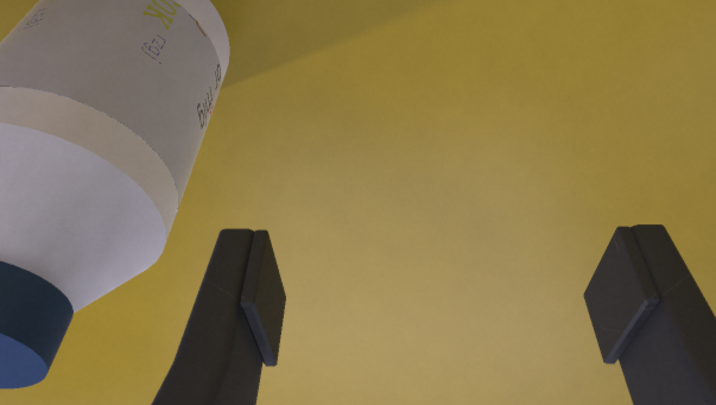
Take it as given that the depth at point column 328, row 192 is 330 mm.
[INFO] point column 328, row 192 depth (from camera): 330 mm
